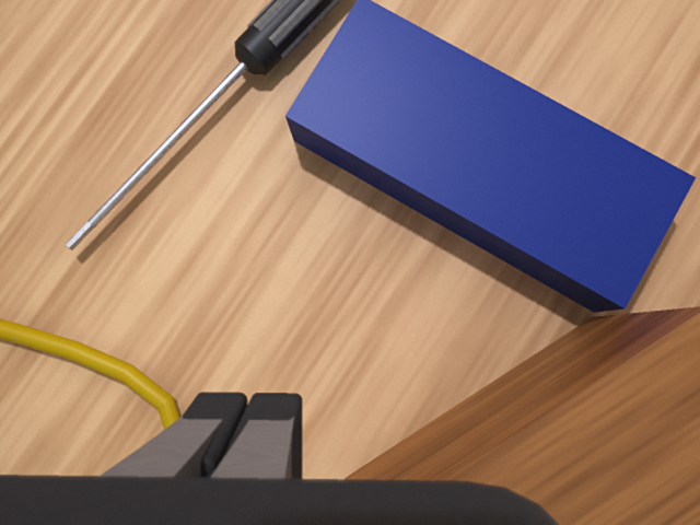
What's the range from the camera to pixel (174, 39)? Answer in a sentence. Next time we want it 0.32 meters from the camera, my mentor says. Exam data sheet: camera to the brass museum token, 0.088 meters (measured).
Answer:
That's 0.215 meters.
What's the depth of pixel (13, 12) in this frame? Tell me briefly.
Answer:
About 0.217 meters.
